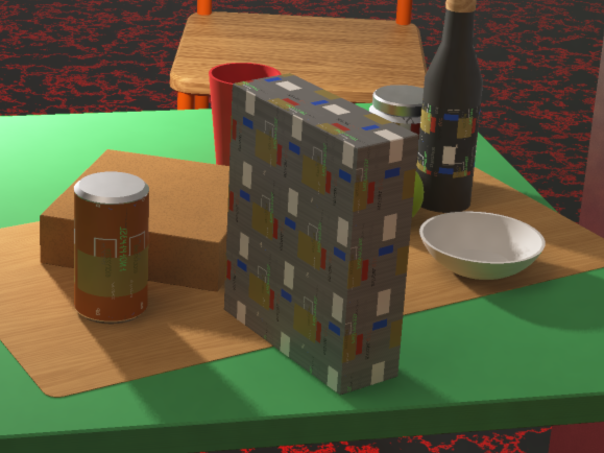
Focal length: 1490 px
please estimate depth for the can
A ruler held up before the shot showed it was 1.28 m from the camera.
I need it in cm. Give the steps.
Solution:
Distance ≈ 128.0 cm (given)
No estimate is needed, so the answer is 128.0 cm.
